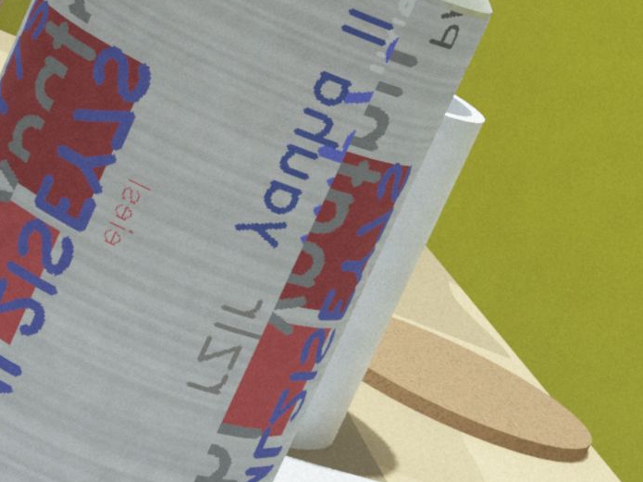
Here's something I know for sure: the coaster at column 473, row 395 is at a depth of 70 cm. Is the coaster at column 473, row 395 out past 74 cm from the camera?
no
